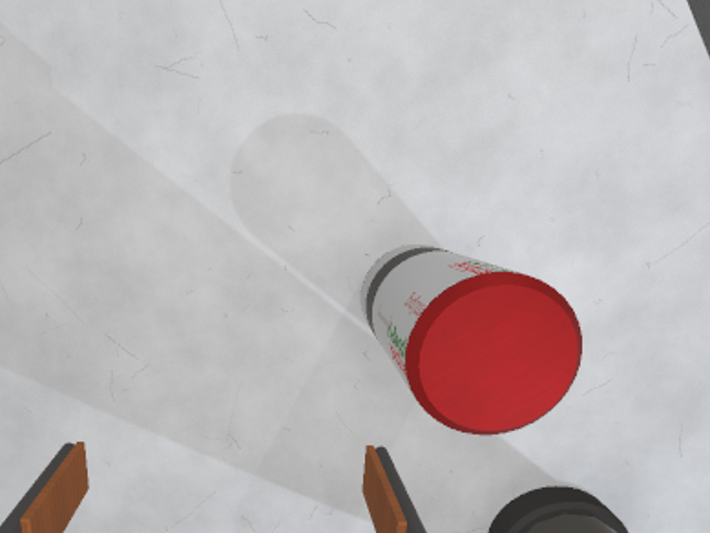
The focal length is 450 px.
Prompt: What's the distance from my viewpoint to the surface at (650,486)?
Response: approx. 0.343 meters

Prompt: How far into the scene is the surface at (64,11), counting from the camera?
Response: approx. 0.244 meters

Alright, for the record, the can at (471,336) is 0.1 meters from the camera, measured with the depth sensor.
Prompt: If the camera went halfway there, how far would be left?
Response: 0.05 meters

